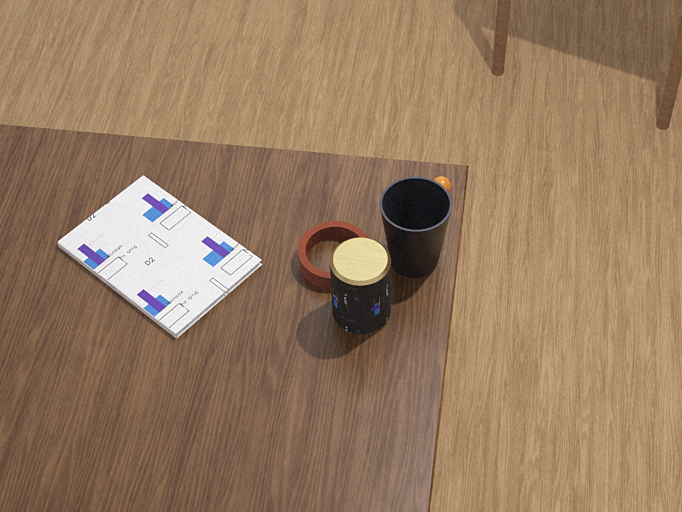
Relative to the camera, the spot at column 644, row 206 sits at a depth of 2.69 m.
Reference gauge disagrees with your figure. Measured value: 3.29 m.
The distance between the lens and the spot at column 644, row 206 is 3.29 m.
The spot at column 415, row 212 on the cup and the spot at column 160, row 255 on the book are 0.41 m apart.
